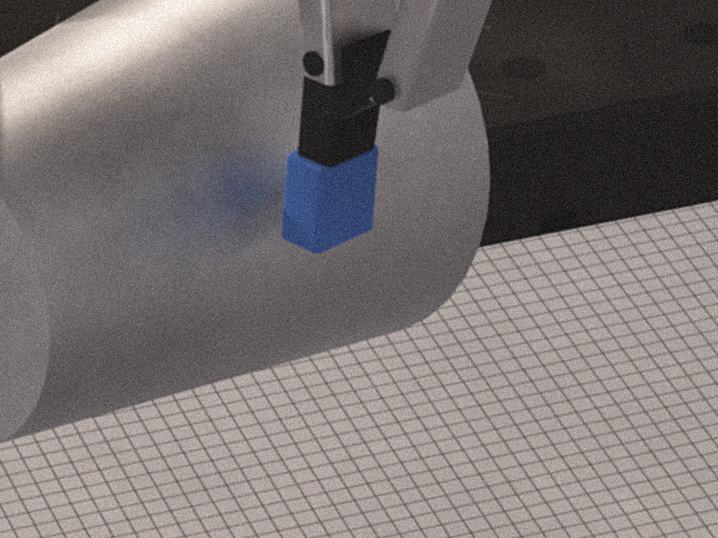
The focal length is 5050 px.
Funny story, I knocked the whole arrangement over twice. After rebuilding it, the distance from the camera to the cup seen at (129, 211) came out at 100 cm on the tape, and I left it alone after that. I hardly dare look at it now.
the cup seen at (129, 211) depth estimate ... 100 cm.
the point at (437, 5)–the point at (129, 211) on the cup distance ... 8.1 cm.
